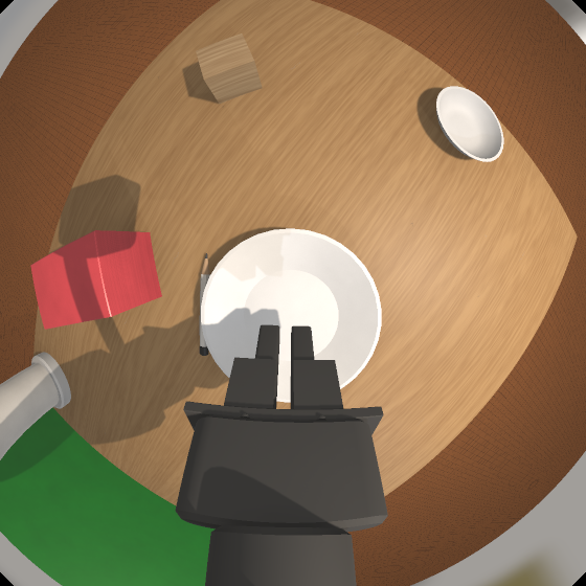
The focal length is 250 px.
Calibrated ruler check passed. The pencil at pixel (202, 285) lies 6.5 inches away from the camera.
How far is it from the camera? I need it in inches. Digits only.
6.5
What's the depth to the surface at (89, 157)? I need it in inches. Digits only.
6.1
